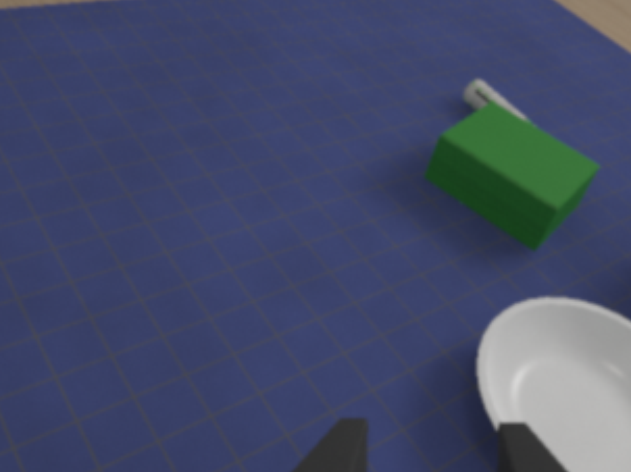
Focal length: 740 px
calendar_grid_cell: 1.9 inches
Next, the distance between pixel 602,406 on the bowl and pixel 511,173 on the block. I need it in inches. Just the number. 4.1
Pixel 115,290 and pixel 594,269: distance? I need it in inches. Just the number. 7.8
